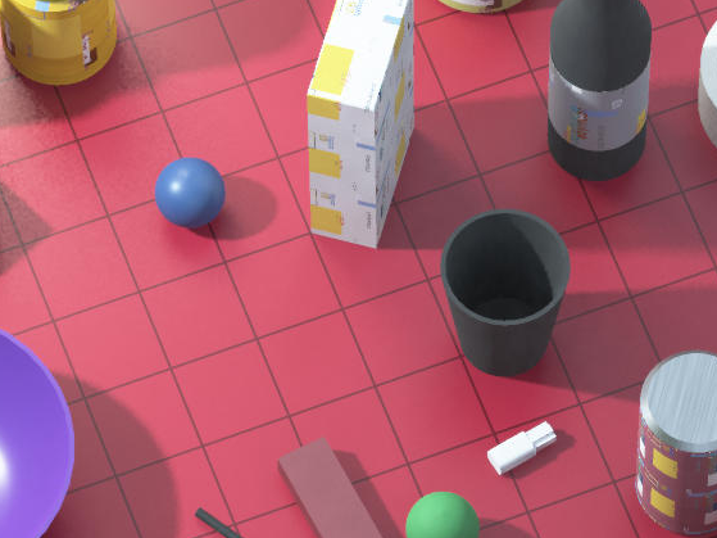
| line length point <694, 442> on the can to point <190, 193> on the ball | 1.2 ft |
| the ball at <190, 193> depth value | 14.9 ft |
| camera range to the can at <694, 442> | 14.3 ft |
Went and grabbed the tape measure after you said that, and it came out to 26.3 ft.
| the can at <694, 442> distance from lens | 26.3 ft |
